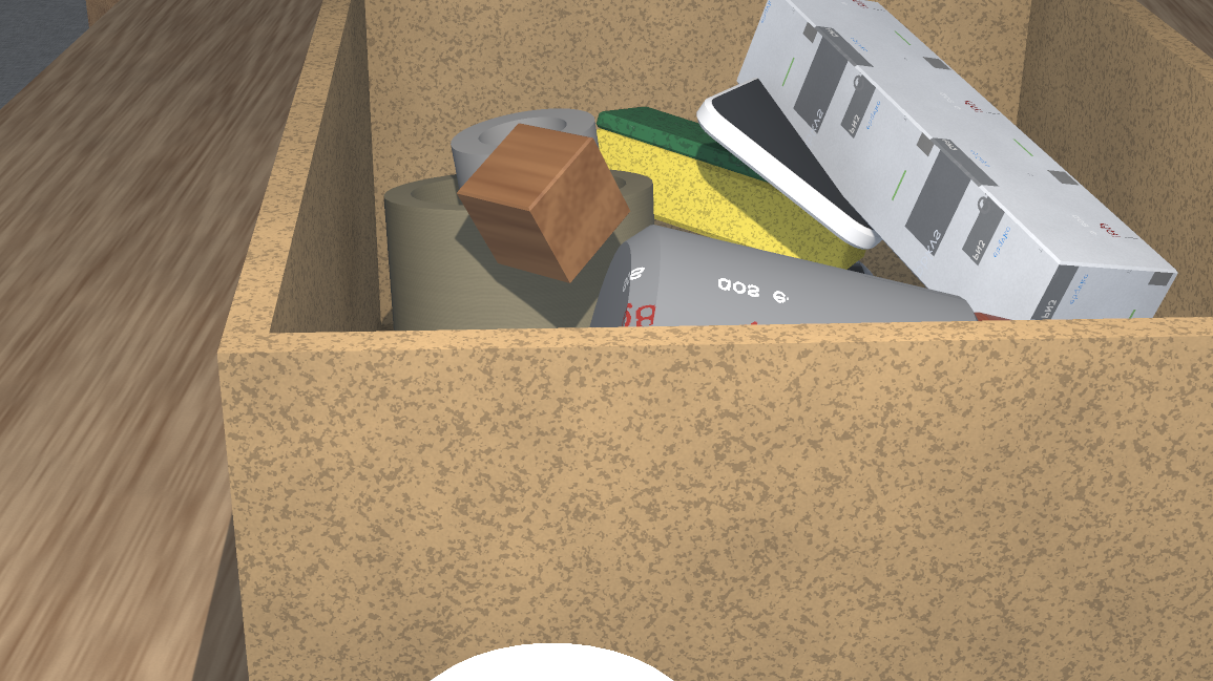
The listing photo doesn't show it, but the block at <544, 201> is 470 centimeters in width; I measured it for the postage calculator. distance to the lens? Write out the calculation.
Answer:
470 centimeters can't be right, so I'll go by the picture.
True size ≈ 4.4 cm
Endpoints: (492, 153), (599, 248)
Apparent size = √((599 - 492)² + (248 - 153)²) = 143 px
Focal length ≈ 1800 px
Distance = focal length × true size / apparent size = 1800 × 4.4 / 143 = 55.4 cm
